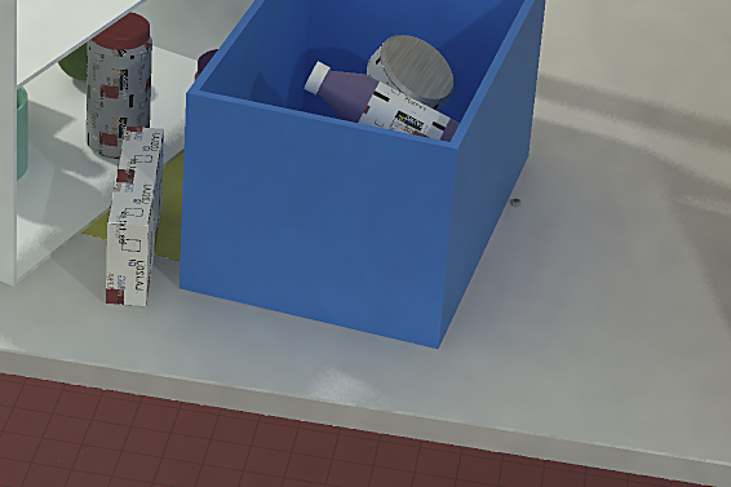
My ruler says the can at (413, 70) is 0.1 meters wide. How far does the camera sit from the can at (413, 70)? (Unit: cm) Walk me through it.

Physical size ≈ 10.0 cm (your figure)
Edges: (379, 49), (453, 88)
Apparent size = √((453 - 379)² + (88 - 49)²) = 84 px
Focal length ≈ 2460 px
Depth = focal length · physical size / apparent size = 2460 · 10.0 / 84 = 292.9 cm
